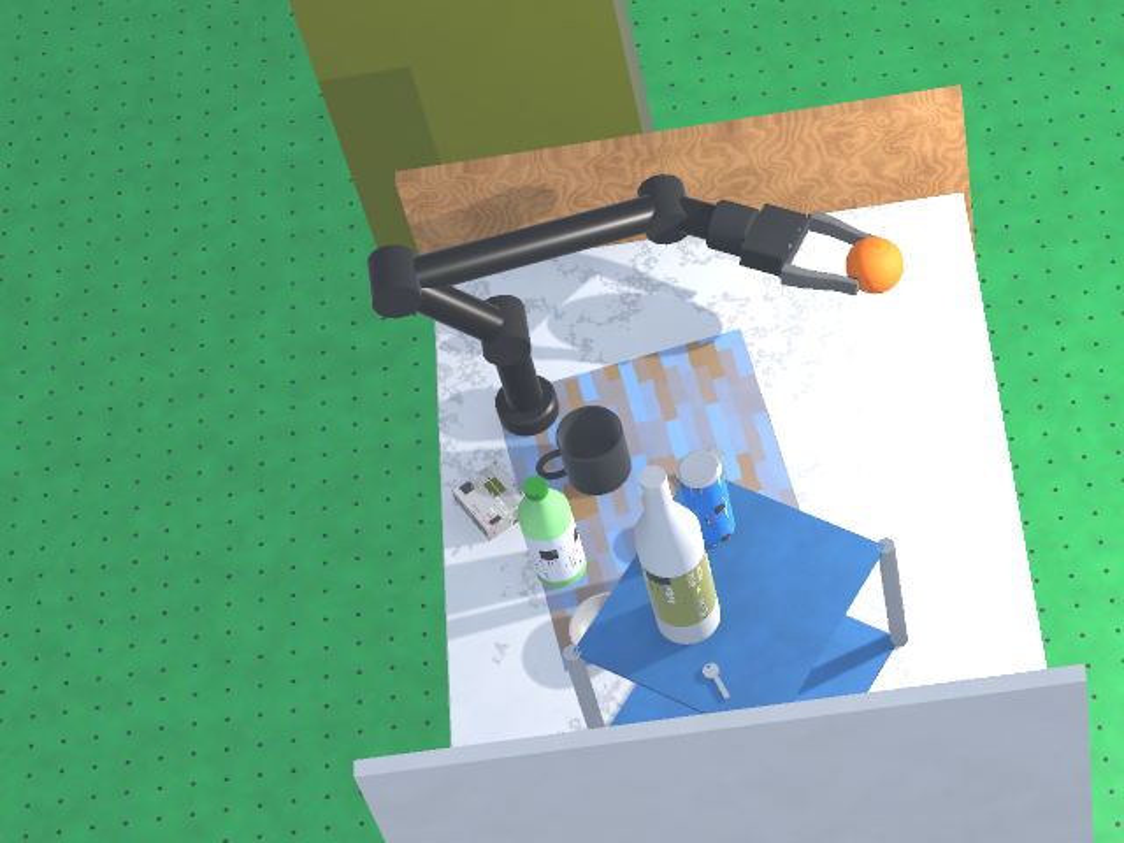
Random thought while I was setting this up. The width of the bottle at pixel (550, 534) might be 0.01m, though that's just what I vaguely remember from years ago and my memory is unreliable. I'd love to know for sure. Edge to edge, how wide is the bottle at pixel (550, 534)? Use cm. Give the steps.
Distance from the camera ≈ 364.4 cm
Opposite edges: (526, 539), (572, 523)
Span in the image = √((572 − 526)² + (539 − 523)²) = 49 px
Focal length ≈ 2890 px
True span = distance from the camera × span in the image / focal length = 364.4 × 49 / 2890 = 6.2 cm
